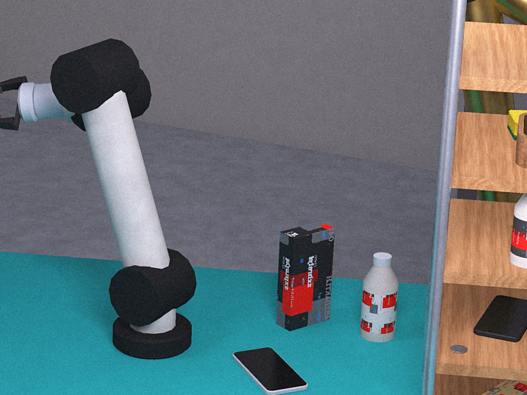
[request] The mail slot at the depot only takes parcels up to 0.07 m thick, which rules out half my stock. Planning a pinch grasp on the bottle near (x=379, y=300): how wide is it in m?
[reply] 0.06 m
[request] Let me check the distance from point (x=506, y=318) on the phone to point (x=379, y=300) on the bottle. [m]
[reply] 0.32 m
